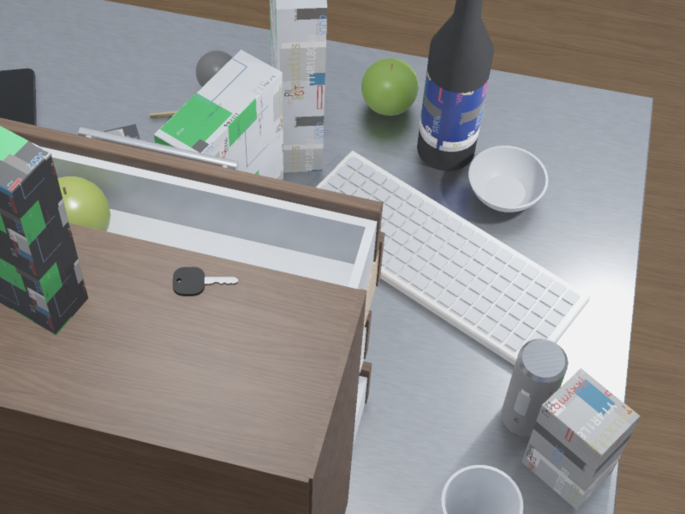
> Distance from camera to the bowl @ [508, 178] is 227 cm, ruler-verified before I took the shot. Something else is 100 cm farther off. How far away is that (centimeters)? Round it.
327
